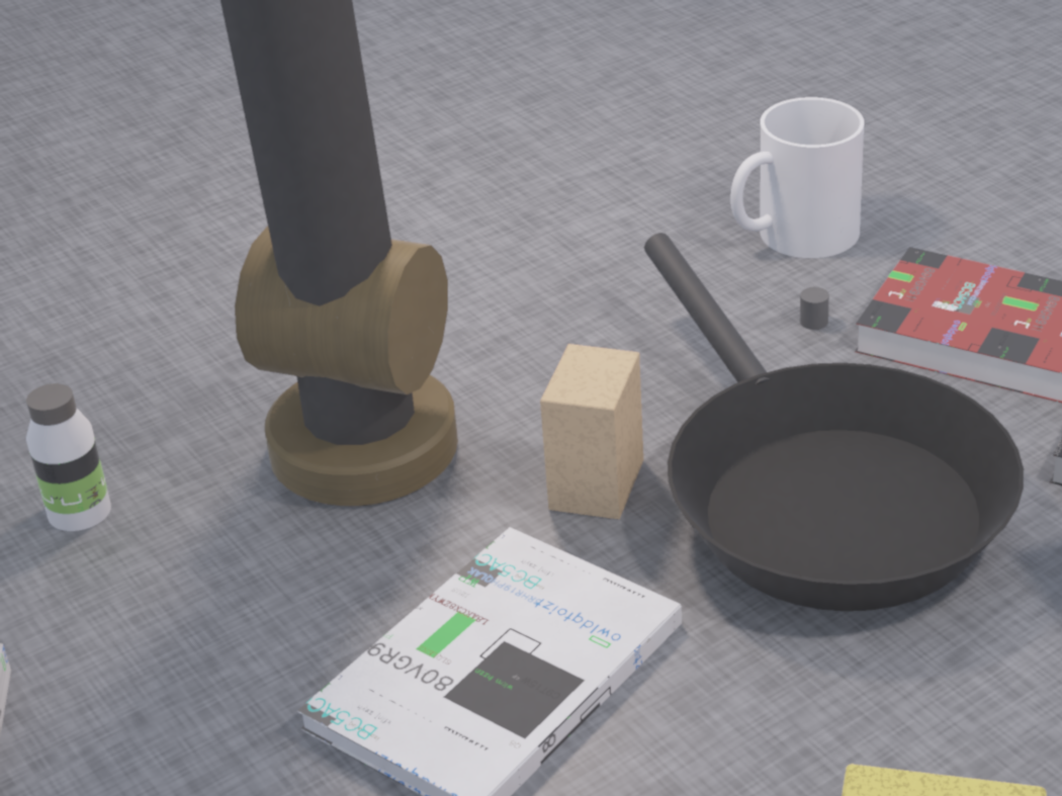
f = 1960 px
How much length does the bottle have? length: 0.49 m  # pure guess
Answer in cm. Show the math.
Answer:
Depth ≈ 132.6 cm
Endpoints: (46, 384), (83, 528)
Size in the image = √((83 - 46)² + (528 - 384)²) = 149 px
Real size = depth · size in the image / focal length = 132.6 · 149 / 1960 = 10.1 cm
